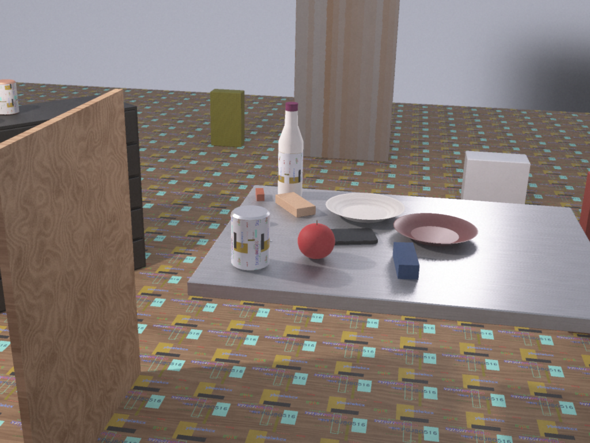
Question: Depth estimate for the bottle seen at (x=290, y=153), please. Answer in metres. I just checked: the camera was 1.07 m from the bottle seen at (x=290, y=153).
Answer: 1.07 m

